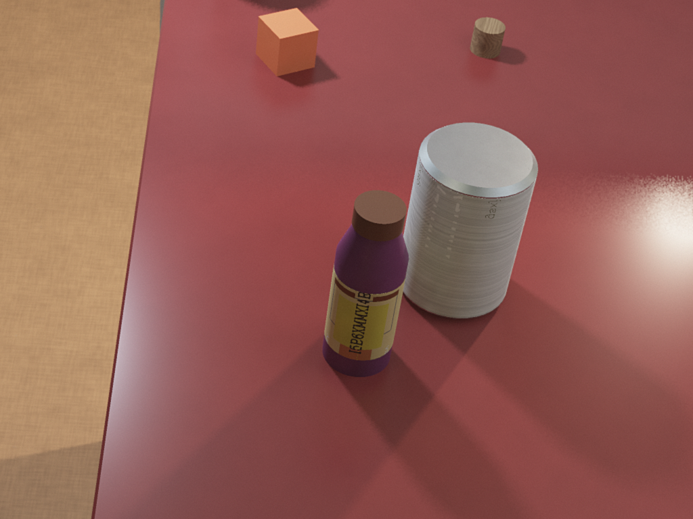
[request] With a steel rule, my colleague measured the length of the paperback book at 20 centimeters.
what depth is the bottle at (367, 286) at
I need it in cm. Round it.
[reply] 75 centimeters
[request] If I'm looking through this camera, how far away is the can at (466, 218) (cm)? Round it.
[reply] 78 centimeters
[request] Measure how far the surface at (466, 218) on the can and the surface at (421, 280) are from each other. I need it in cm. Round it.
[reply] 6 centimeters
